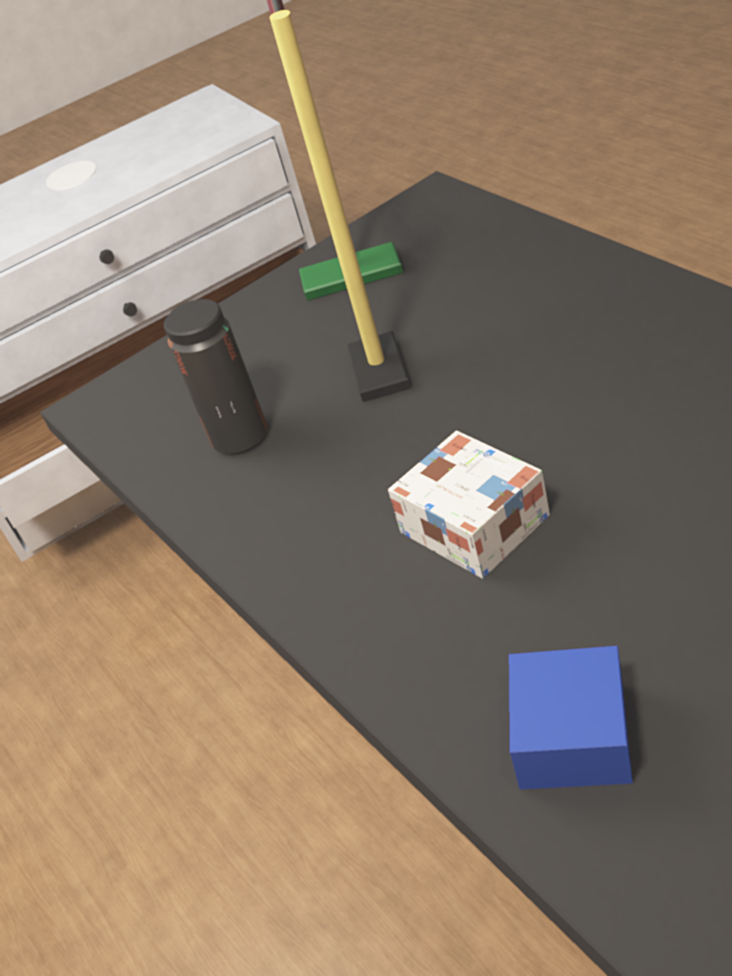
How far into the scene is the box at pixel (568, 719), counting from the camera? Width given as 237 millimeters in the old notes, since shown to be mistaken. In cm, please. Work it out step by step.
Real size ≈ 7.9 cm
Endpoints: (509, 723), (625, 714)
Size in the image = √((625 − 509)² + (723 − 714)²) = 116 px
Focal length ≈ 1160 px
Depth = focal length × real size ÷ size in the image = 1160 × 7.9 ÷ 116 = 79.0 cm
